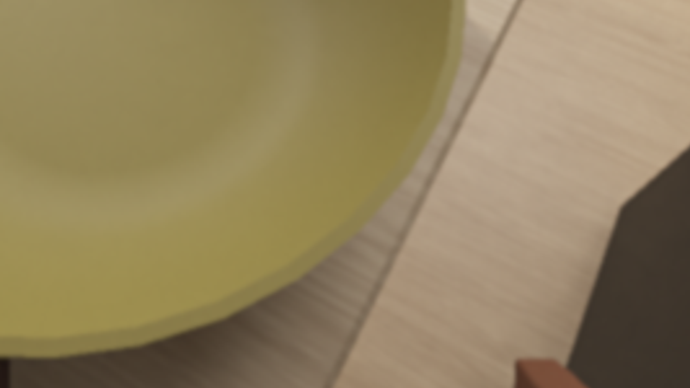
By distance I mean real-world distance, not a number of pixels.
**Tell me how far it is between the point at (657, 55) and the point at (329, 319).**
121.4 cm

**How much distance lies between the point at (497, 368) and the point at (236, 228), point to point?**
90.3 cm

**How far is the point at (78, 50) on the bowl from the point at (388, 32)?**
7.8 cm

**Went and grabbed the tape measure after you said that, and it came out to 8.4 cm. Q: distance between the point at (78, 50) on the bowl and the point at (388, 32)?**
8.4 cm

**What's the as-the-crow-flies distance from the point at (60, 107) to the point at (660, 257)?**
86.3 cm

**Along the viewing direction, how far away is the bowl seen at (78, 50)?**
18.4 cm

